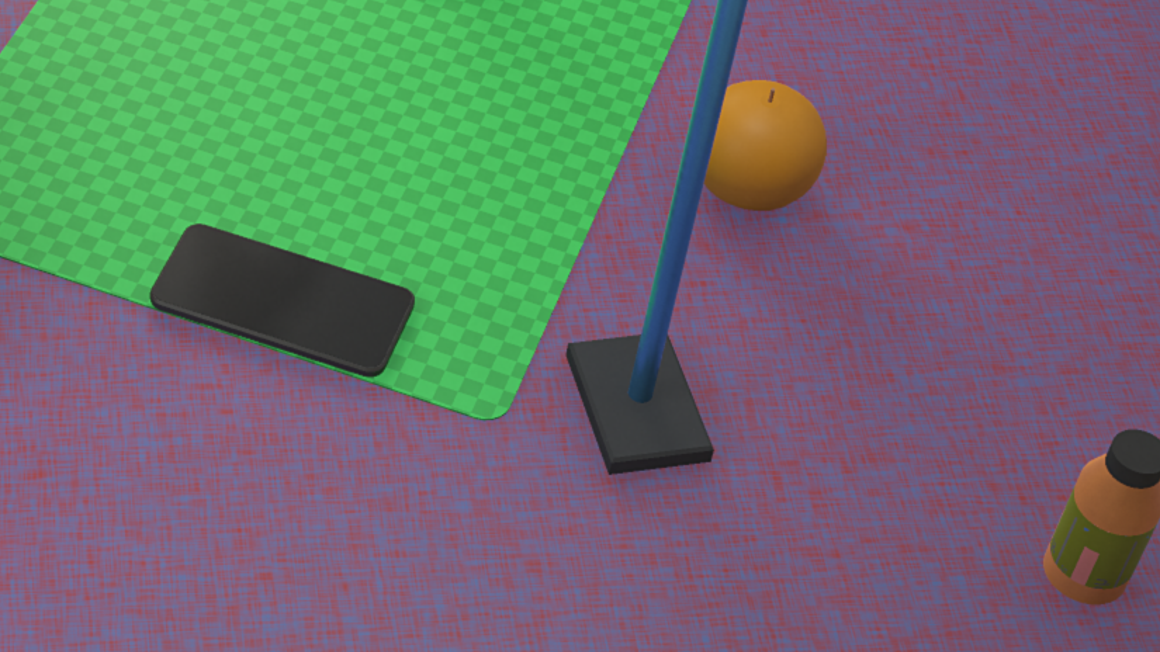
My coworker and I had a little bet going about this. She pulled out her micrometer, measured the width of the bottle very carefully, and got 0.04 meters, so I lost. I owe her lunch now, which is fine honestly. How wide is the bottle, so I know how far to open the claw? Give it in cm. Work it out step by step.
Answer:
Real size ≈ 4.0 cm, as given
There's nothing to calculate: the width is 4.0 cm.
